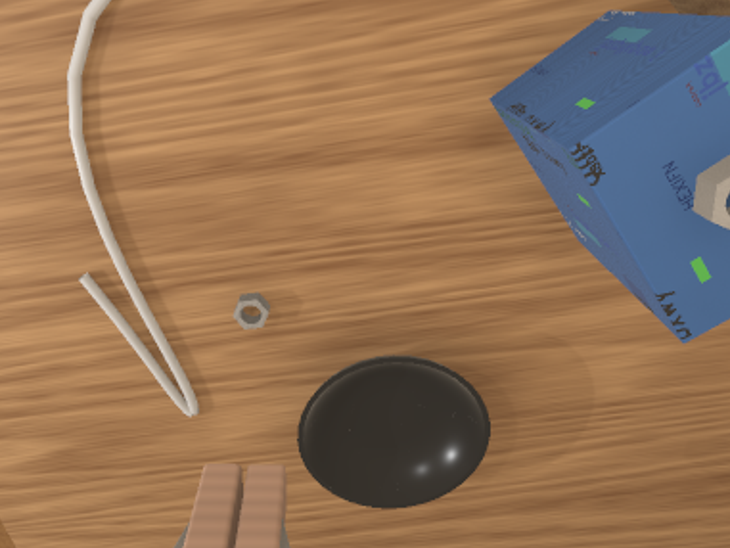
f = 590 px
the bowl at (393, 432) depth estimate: 335 millimetres
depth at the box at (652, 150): 179 millimetres
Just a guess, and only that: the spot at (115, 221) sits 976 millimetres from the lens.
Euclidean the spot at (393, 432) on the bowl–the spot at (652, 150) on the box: 212 millimetres
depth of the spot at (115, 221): 277 millimetres
